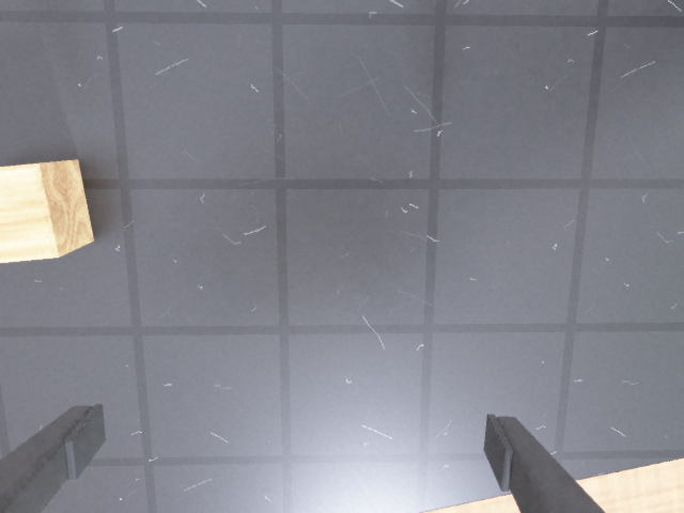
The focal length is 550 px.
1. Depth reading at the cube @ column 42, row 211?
About 0.16 m.
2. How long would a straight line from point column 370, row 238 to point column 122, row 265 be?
About 0.09 m.
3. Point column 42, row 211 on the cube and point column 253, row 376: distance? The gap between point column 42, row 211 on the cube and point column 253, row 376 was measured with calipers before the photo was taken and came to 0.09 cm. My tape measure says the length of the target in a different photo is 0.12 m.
I think there's been a mix-up: it looks like 0.09 m, not 0.09 cm.
